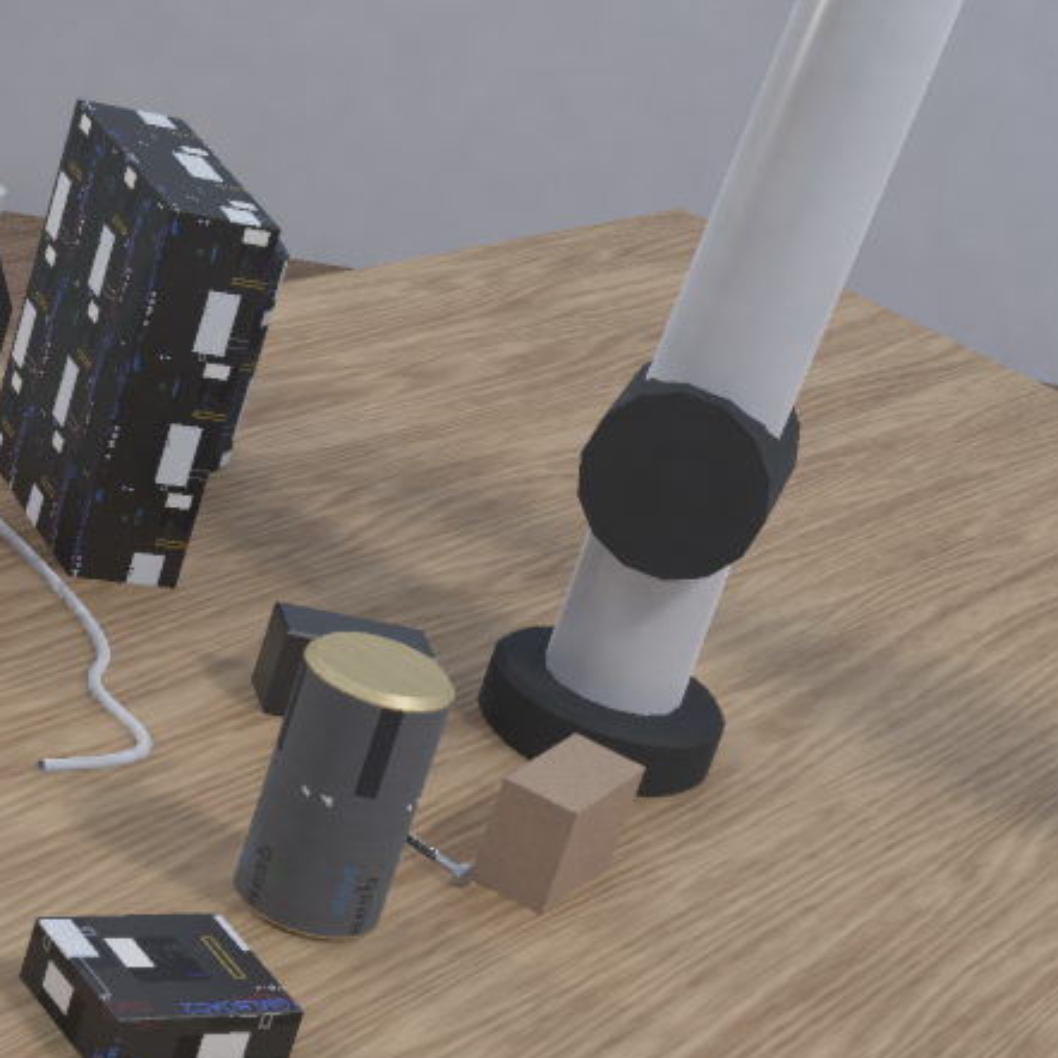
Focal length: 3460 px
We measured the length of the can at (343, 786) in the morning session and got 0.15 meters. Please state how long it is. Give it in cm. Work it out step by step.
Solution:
Real size ≈ 15.0 cm (from the question)
There's nothing to calculate: the length is 15.0 cm.
